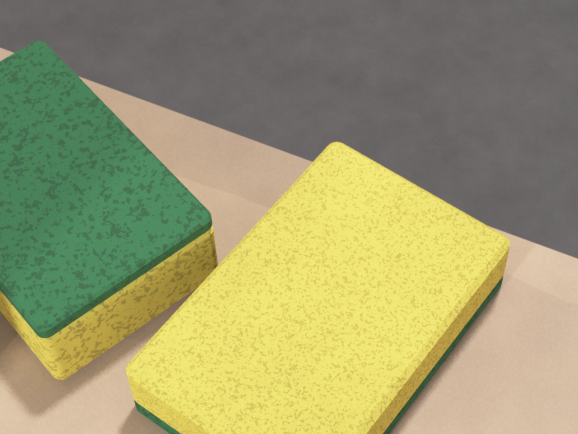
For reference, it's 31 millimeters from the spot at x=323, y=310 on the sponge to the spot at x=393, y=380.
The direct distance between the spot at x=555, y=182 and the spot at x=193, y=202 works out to 1101 millimeters.
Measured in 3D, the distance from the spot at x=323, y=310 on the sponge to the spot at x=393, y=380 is 31 millimeters.
